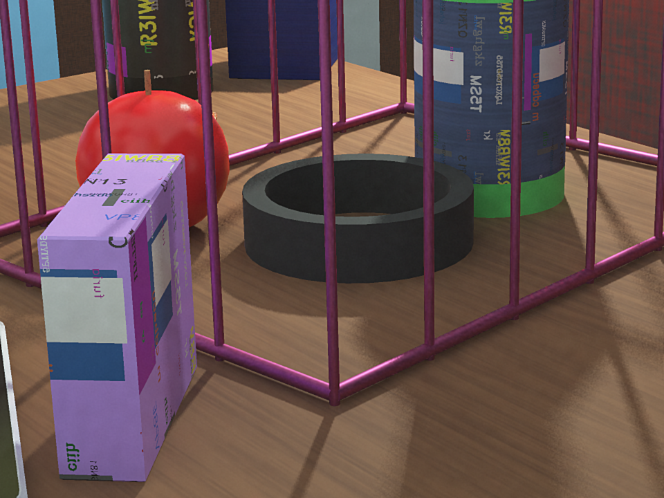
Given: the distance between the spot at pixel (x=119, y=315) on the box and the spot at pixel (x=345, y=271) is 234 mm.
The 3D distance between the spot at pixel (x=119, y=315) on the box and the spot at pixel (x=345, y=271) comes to 234 mm.
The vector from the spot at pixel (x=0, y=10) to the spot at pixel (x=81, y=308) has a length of 234 mm.
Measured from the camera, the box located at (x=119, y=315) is 597 mm away.
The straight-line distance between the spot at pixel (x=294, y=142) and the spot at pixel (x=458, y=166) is 174 mm.
